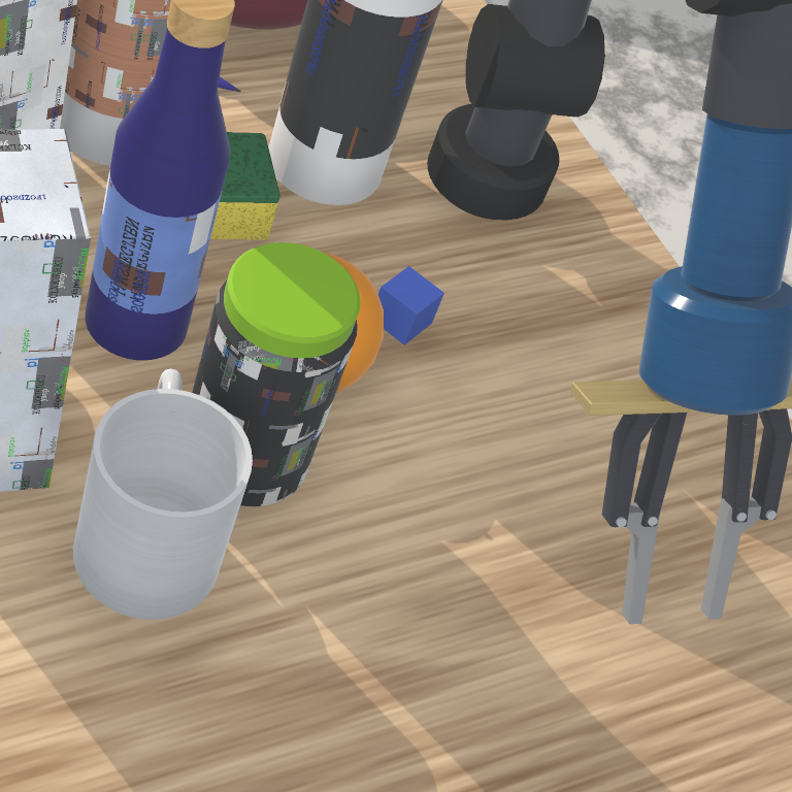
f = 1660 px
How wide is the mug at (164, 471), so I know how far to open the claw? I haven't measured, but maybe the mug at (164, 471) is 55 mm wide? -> 73 mm.
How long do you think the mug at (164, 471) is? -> 116 mm.
